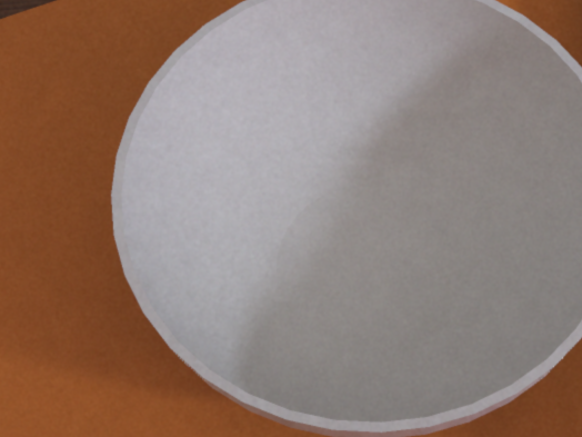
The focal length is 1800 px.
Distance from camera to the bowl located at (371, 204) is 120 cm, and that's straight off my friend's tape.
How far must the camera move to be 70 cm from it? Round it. 50 cm
